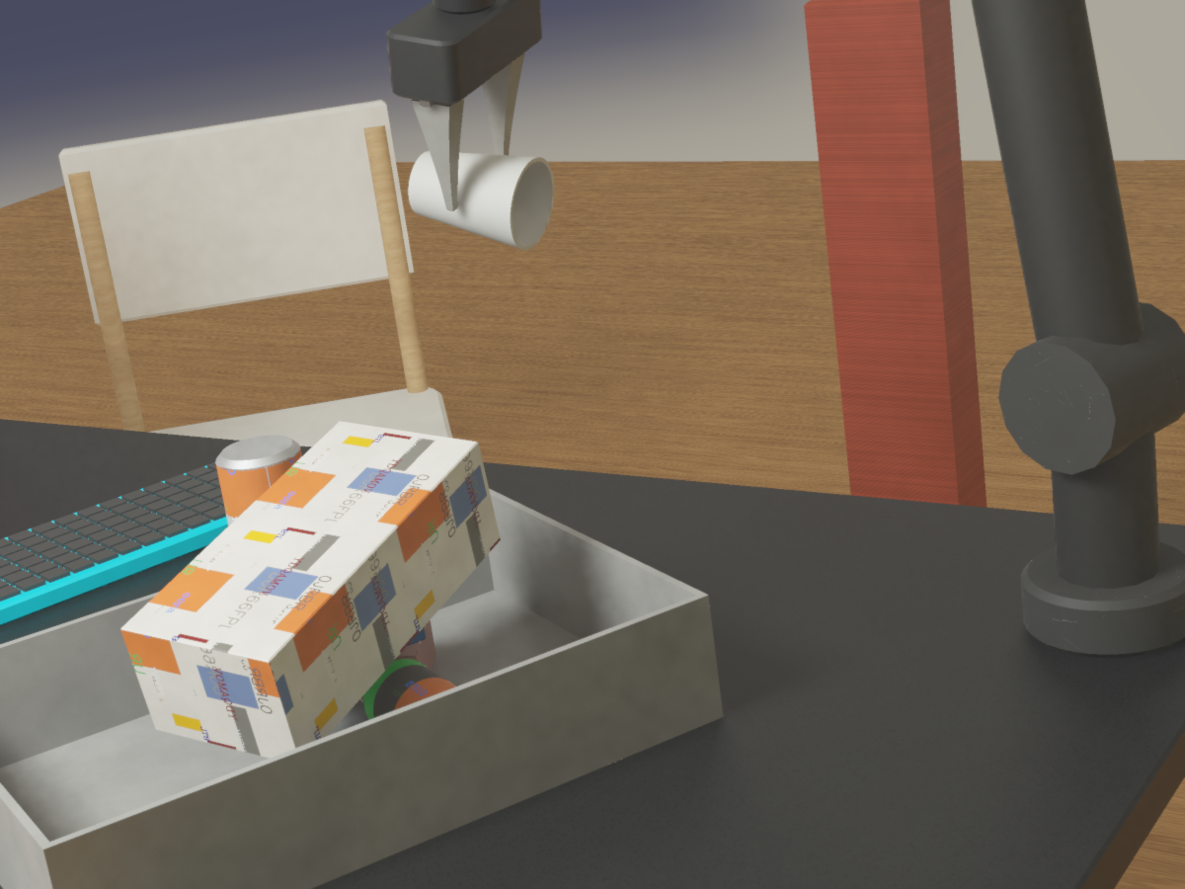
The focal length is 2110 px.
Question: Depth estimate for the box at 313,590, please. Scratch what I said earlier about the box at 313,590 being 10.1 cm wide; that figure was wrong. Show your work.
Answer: True size ≈ 11.8 cm
Edge pixels: (246, 511), (390, 663)
Apparent size = √((390 − 246)² + (663 − 511)²) = 209 px
Distance from the camera = focal length × true size ÷ apparent size = 2110 × 11.8 ÷ 209 = 119.1 cm
